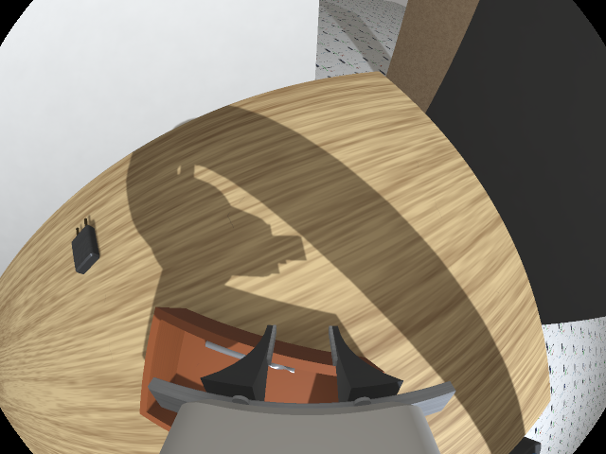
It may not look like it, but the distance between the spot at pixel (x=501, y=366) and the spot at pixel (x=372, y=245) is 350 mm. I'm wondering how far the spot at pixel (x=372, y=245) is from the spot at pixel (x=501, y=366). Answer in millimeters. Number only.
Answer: 350
